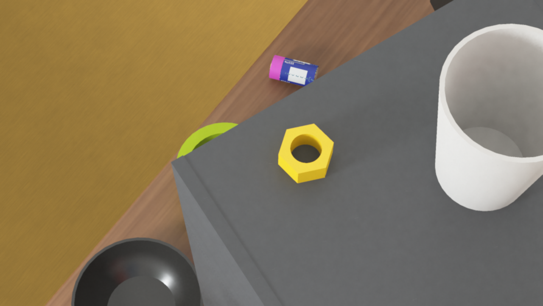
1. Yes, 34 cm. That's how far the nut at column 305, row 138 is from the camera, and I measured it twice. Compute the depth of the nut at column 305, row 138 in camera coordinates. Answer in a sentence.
No need to estimate: it's 34 cm.
